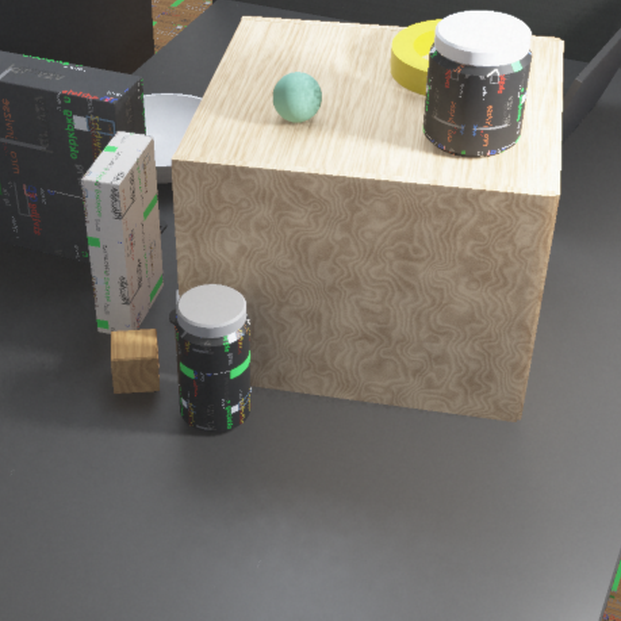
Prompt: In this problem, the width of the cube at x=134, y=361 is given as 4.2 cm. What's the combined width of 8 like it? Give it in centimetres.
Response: 33.6

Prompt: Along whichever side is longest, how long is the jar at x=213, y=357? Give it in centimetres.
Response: 13.3

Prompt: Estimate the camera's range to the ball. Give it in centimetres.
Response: 101.1

